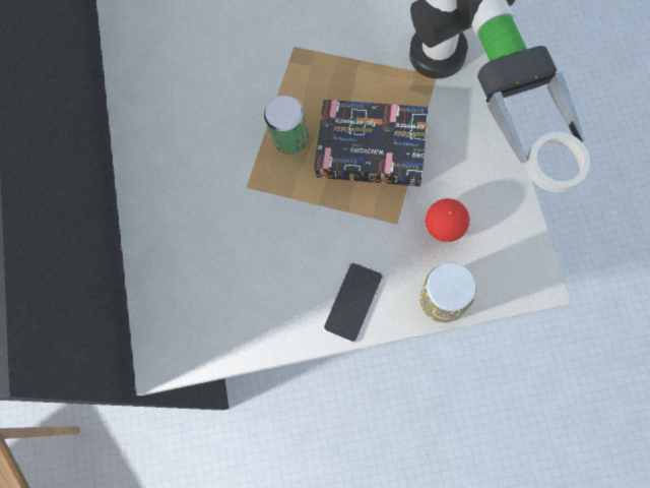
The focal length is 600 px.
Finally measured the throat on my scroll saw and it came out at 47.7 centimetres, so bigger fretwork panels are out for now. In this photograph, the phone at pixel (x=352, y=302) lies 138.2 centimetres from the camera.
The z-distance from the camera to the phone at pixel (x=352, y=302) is 138.2 centimetres.
